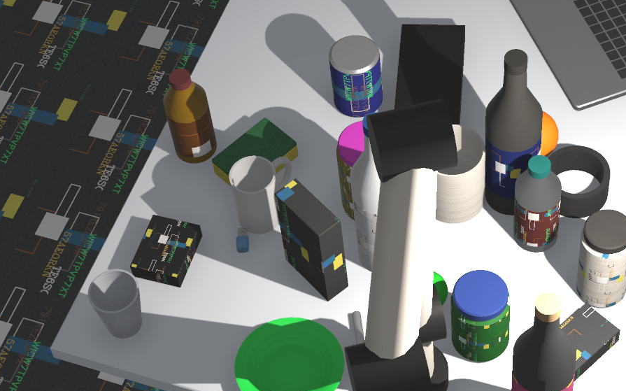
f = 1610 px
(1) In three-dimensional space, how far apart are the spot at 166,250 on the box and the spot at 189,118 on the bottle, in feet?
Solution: Straight line: 0.6 feet.
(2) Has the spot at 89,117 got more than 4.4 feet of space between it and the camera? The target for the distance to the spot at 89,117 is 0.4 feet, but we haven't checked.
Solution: yep
